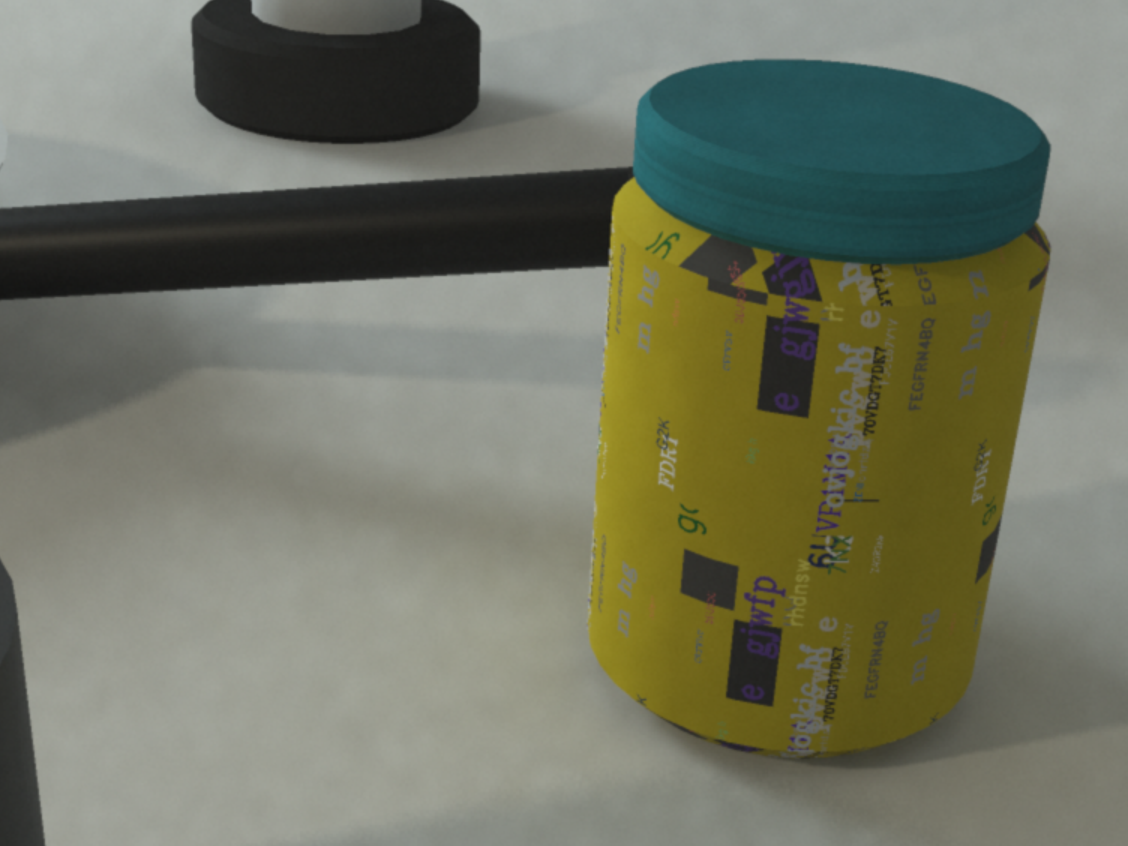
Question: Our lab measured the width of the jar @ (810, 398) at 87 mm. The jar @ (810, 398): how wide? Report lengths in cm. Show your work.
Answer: True span ~ 8.7 cm, as given
Answer: 8.7 cm
